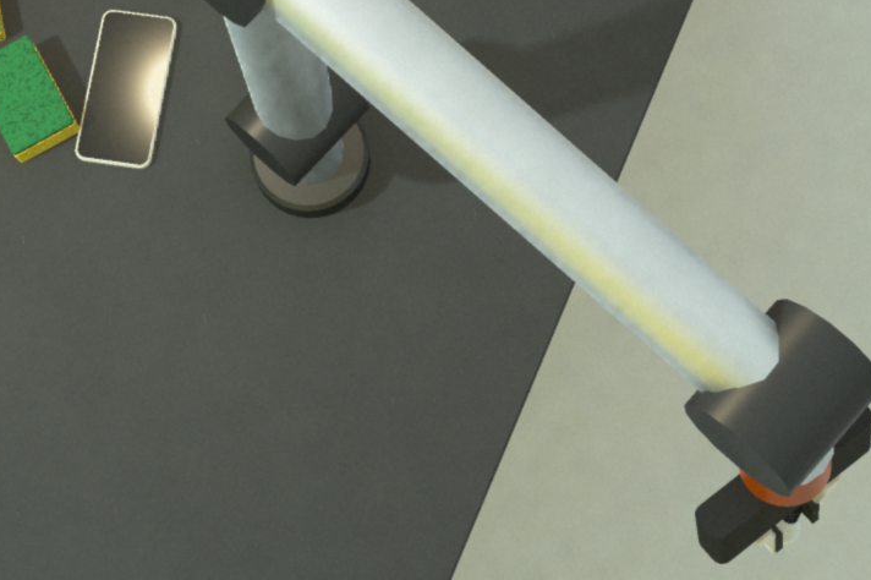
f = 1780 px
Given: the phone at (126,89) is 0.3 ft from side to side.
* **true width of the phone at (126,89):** 0.3 ft.
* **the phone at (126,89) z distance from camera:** 7.1 ft.
